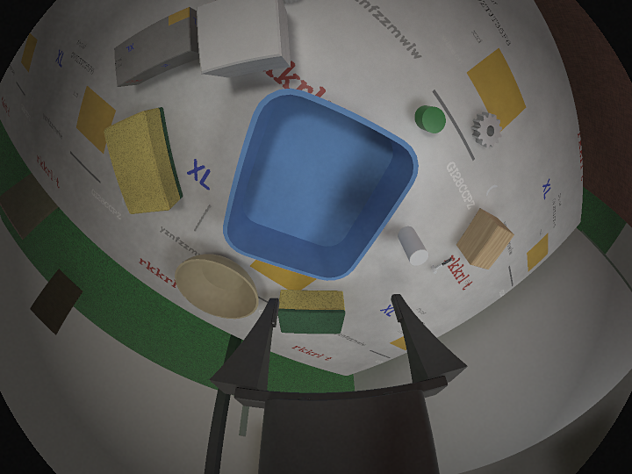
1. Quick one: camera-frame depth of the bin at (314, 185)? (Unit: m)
The bin at (314, 185) has a depth from the camera of 0.21 metres.
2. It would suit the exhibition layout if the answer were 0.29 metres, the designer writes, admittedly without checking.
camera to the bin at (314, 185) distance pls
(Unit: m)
The camera sees the bin at (314, 185) at a depth of 0.21 metres.
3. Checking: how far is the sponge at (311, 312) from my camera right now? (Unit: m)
The scene depth at the sponge at (311, 312) is 0.27 metres.
